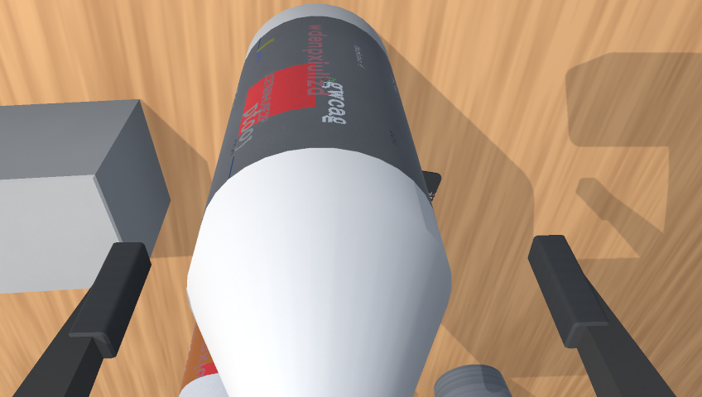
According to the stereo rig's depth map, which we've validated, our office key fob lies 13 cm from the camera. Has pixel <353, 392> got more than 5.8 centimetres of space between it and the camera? yes
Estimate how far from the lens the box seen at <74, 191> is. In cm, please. approx. 17.6 centimetres
